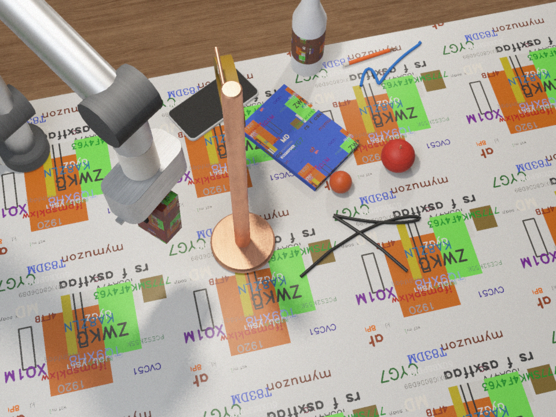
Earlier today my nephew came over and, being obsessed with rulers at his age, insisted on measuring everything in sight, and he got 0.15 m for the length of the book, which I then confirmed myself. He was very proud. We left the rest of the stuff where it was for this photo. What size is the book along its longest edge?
0.15 m
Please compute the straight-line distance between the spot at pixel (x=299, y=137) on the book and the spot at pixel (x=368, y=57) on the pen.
0.18 m
